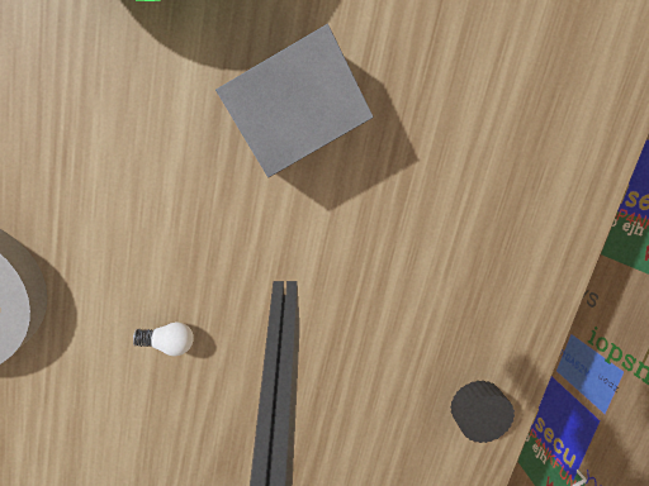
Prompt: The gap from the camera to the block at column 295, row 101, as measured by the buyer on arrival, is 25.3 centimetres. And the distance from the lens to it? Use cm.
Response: 25.3

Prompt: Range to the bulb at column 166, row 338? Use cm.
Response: 31.4

